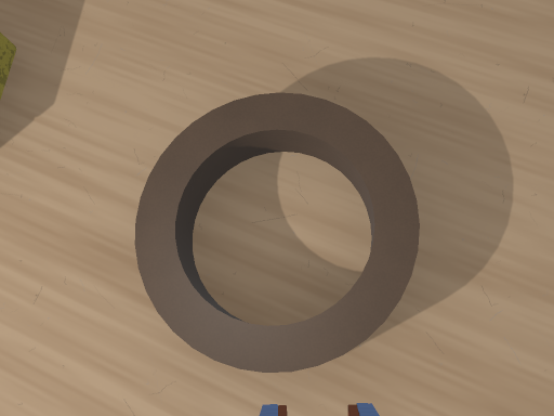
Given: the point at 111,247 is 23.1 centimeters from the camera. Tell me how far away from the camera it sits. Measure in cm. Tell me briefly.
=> 23.1cm from the camera.
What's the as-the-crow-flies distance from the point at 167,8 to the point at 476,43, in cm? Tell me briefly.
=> Straight line: 14.7cm.
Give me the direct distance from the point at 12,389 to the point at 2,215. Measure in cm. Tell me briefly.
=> It comes to 7.7cm.
